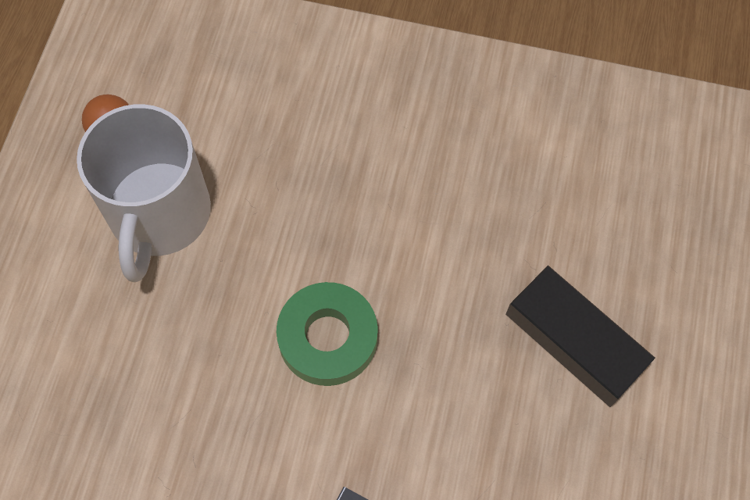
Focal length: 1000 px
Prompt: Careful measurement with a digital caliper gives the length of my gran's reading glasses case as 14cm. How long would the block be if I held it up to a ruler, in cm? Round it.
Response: 10

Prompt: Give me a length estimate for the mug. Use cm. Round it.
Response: 11

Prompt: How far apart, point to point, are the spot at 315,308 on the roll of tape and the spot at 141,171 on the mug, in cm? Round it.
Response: 18

